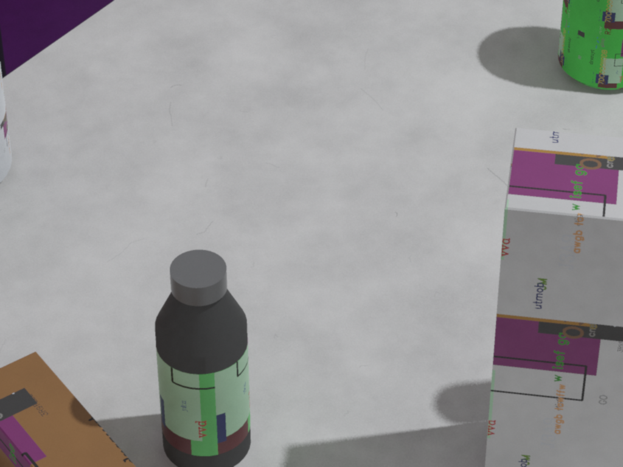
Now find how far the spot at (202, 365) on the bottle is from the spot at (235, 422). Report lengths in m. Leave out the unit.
0.054

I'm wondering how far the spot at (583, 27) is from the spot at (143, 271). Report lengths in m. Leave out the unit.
0.342

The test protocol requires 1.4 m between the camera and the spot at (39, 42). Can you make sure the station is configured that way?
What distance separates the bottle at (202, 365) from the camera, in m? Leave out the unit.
1.14

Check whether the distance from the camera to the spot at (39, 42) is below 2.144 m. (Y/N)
N

